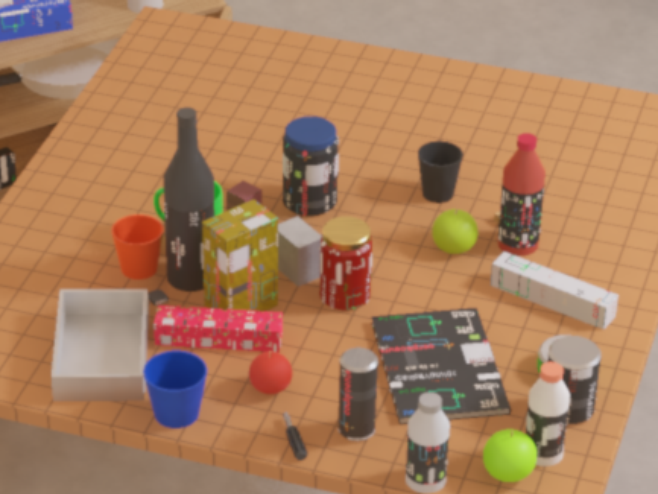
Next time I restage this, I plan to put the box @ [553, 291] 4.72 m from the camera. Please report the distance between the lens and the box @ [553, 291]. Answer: around 3.39 m
